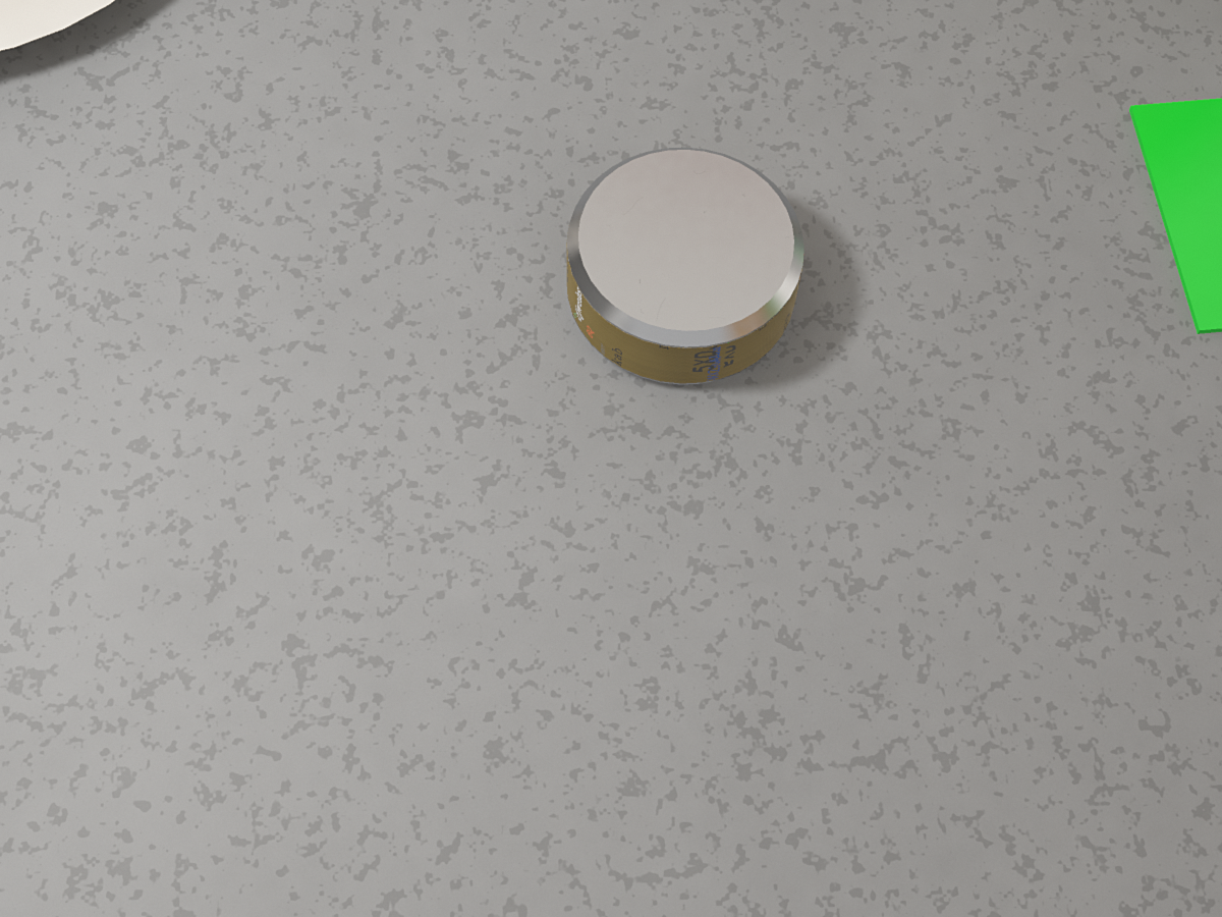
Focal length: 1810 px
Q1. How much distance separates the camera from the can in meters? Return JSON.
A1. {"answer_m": 0.638}

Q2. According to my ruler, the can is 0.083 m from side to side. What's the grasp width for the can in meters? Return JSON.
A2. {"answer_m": 0.083}

